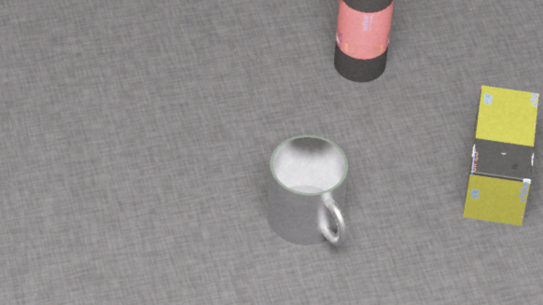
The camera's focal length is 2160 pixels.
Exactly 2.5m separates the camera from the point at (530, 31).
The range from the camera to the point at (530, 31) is 2.5m.
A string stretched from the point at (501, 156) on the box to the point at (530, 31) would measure 0.27m.
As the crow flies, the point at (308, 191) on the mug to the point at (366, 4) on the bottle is 0.21m.
